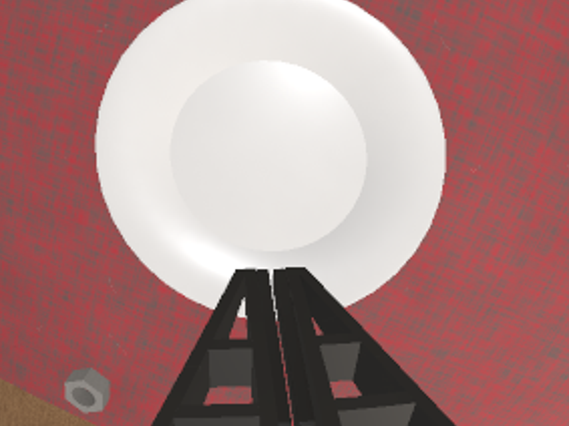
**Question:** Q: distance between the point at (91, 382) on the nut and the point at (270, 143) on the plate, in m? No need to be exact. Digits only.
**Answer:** 0.23

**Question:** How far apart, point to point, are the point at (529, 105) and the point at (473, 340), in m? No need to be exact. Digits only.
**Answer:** 0.16

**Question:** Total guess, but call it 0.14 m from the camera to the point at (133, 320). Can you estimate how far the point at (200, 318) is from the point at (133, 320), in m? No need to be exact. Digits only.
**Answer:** 0.05

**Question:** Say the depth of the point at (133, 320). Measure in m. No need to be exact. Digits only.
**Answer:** 0.36

